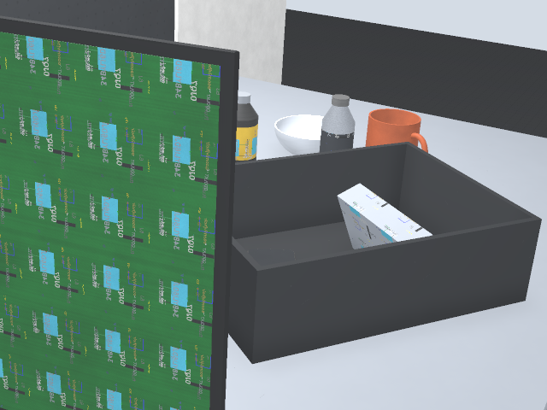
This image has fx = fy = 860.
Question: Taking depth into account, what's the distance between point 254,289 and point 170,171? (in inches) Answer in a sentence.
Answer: The Euclidean distance from point 254,289 to point 170,171 measures 15.5 inches.

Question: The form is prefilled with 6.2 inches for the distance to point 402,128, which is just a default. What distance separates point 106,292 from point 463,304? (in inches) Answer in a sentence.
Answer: The segment joining point 106,292 and point 463,304 has a length of 23.5 inches.

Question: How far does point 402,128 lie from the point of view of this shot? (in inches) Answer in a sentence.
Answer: Seen from the camera, point 402,128 lies at a depth of 57 inches.

